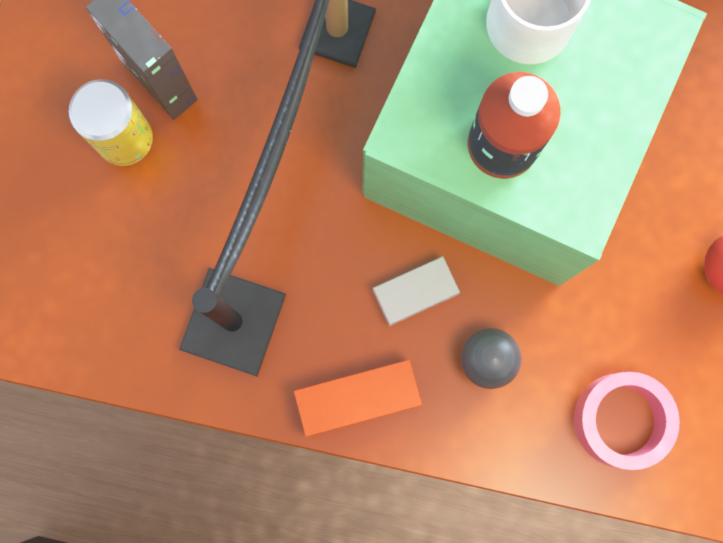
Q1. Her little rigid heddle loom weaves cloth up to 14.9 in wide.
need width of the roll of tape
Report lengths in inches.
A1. About 4.3 in.

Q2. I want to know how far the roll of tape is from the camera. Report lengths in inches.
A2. About 46.1 in.

